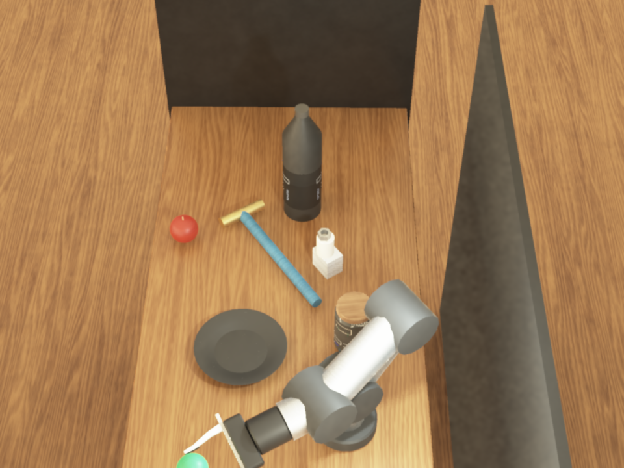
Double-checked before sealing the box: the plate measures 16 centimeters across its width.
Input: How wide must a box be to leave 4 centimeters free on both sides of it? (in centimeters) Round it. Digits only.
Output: 24
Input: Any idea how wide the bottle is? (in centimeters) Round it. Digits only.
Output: 7
